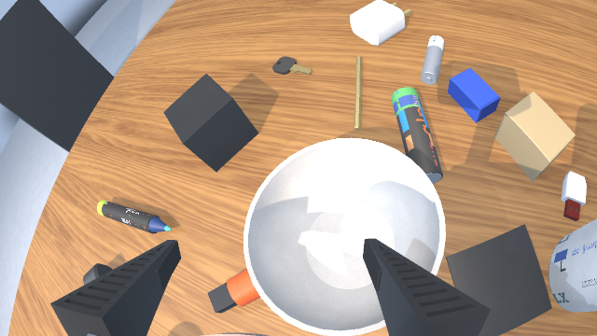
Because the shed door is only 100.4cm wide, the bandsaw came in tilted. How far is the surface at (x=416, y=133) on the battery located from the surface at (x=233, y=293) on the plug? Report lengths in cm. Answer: About 15.6 centimeters.
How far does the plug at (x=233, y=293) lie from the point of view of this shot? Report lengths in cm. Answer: About 16.9 centimeters.
